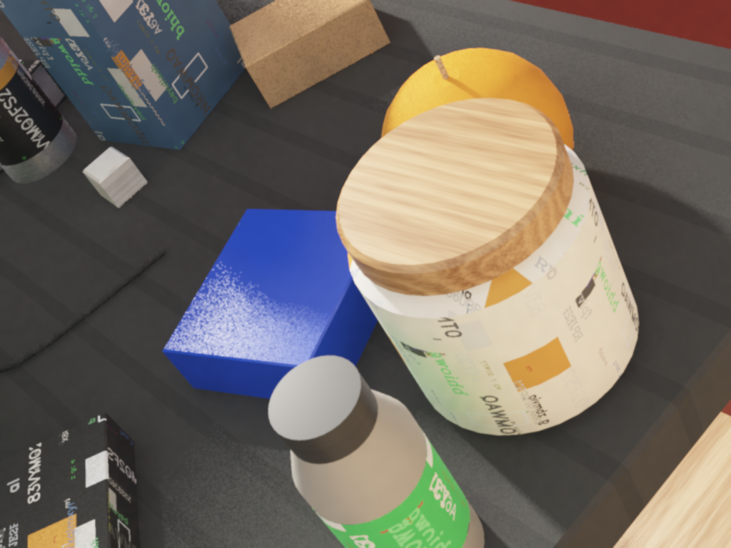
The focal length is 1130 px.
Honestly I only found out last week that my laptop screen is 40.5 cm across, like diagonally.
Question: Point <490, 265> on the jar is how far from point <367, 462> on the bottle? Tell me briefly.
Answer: About 7.1 cm apart.

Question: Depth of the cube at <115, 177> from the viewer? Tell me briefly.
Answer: 60.3 cm.

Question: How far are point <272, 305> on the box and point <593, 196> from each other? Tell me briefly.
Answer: Straight line: 15.1 cm.

